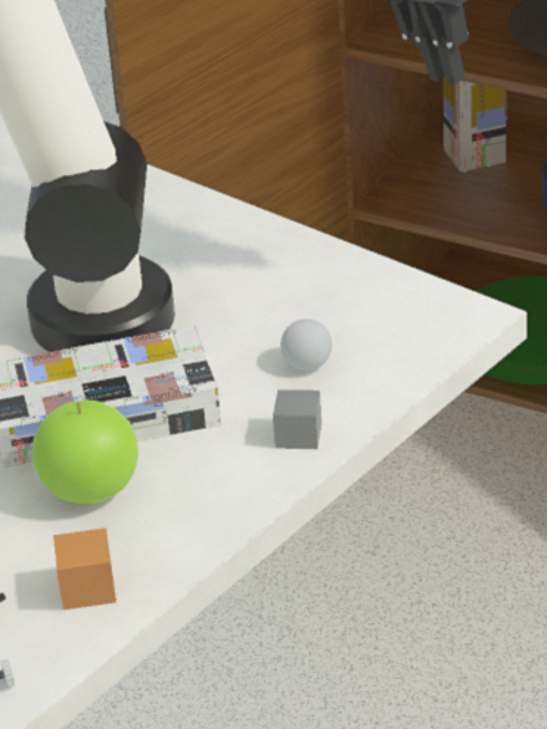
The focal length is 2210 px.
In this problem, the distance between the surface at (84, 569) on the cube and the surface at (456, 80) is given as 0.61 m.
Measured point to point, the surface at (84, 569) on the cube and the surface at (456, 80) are 0.61 m apart.
